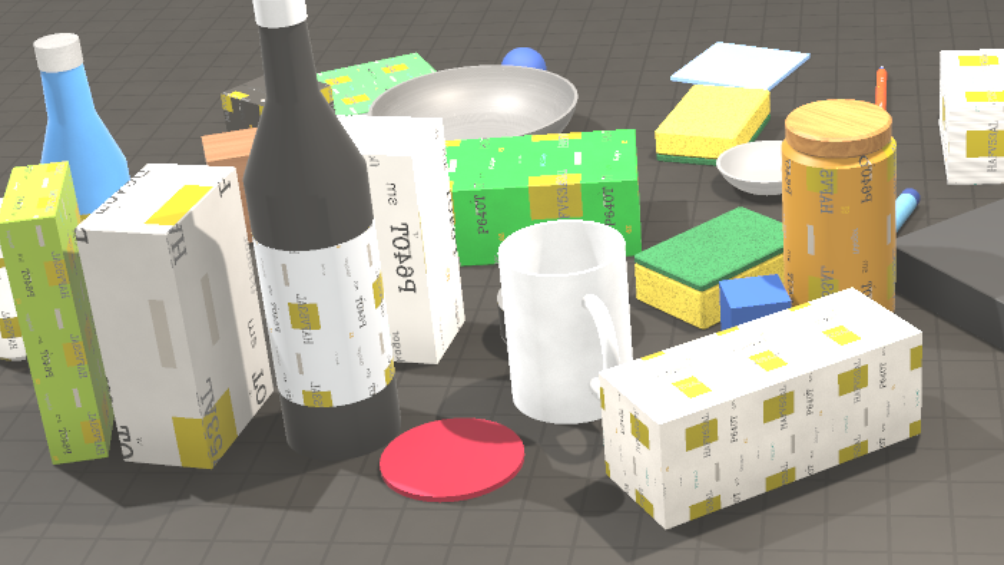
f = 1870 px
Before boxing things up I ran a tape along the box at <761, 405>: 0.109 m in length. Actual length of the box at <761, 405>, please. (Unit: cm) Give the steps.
True span = 10.9 cm (as stated)
No estimate is needed, so the answer is 10.9 cm.
